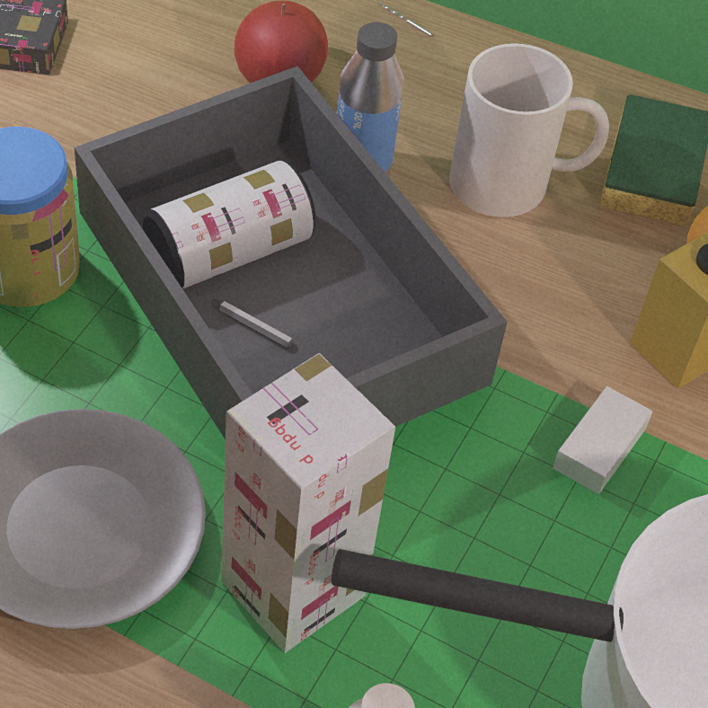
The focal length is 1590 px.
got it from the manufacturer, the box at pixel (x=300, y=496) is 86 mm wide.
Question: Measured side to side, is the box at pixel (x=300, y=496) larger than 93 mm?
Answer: No

